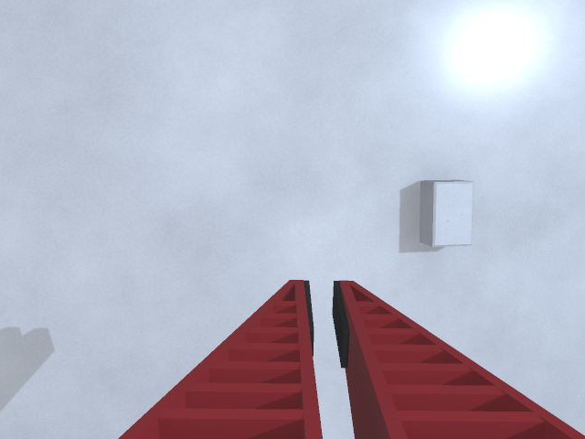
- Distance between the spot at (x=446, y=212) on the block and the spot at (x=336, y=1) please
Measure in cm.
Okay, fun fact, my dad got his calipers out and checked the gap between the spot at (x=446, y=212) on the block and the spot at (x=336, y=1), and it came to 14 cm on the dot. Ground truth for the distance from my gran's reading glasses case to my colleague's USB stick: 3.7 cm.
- From what you told me, 14 cm.
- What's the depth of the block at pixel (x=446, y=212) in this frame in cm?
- The camera is 34.4 cm from the block at pixel (x=446, y=212).
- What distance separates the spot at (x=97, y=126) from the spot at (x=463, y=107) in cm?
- It comes to 22 cm.
